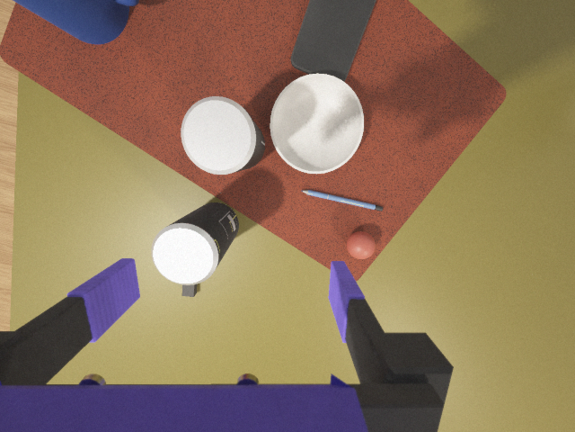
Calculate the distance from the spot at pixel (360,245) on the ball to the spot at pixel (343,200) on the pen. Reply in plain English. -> 6.7cm or so.
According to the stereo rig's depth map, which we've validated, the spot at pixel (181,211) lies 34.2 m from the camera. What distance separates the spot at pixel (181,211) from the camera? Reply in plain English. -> That 34.2 m doesn't fit this picture. I'd estimate 34.2cm.
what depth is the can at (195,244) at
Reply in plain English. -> About 22.6cm.
